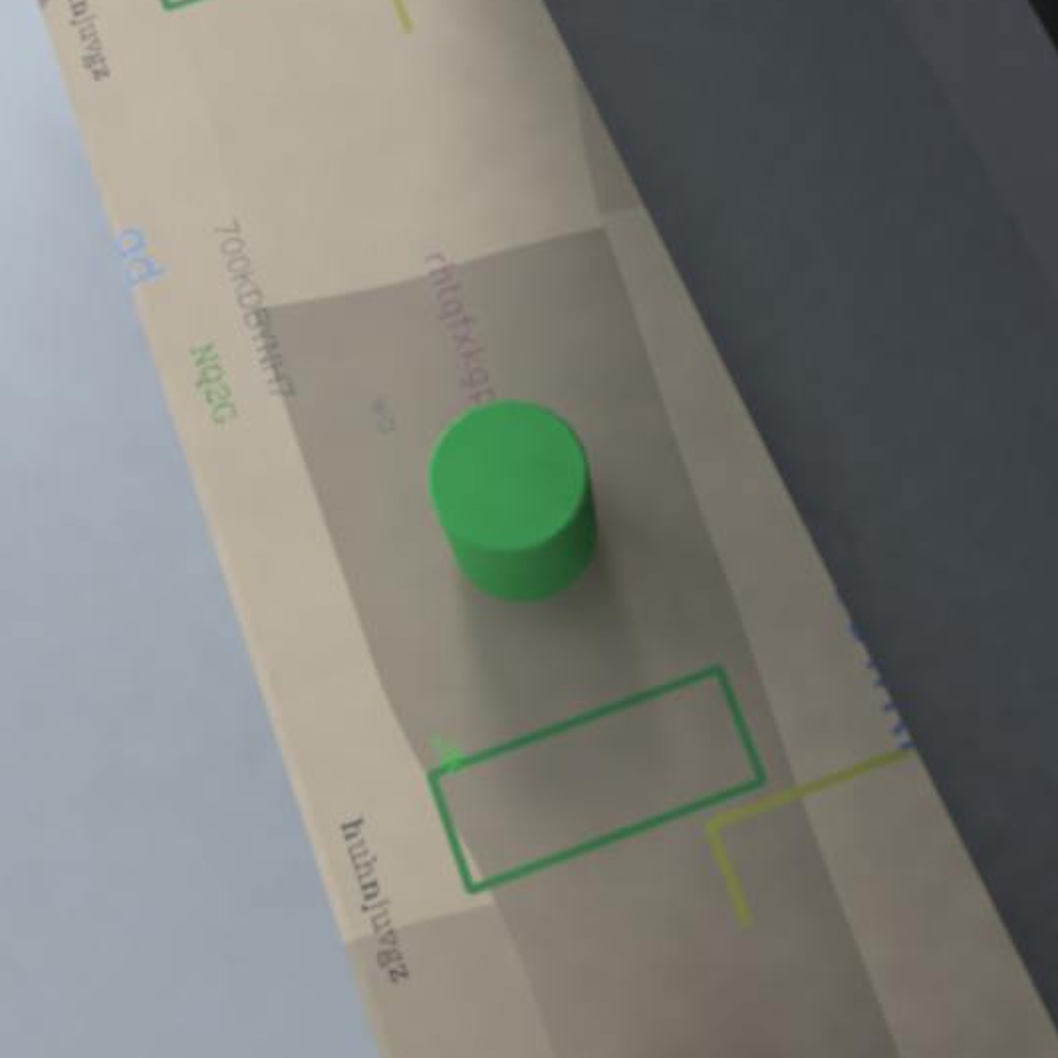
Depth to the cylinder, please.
Roughly 322 mm.
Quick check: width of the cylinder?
Roughly 23 mm.
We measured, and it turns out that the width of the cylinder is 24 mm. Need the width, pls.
24 mm.
